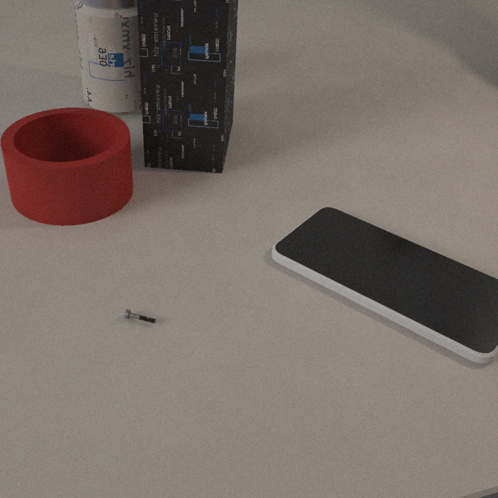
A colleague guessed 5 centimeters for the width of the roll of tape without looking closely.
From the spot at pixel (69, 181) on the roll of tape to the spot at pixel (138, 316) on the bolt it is 11.8 centimeters.
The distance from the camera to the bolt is 40.4 centimeters.
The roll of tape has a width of 9 centimeters.
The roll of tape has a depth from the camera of 46.1 centimeters.
